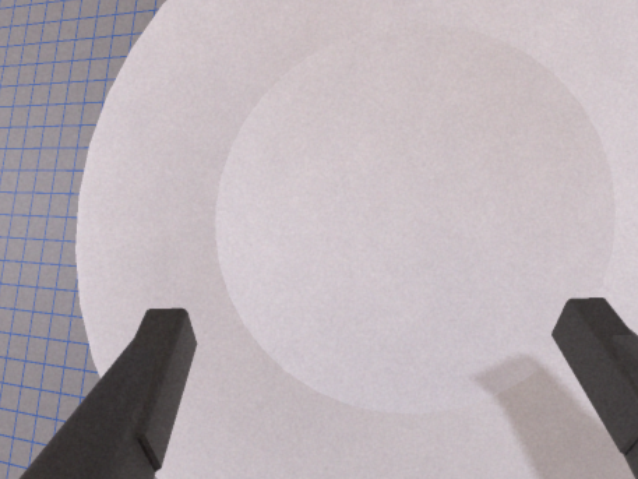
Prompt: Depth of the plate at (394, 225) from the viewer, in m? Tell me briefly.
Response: About 0.132 m.

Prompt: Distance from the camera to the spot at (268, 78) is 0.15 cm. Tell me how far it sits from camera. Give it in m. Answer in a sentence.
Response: I think there's been a mix-up: it looks like 0.15 m, not 0.15 cm.

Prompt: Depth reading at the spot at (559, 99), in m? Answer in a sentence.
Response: The camera is 0.122 m from the spot at (559, 99).

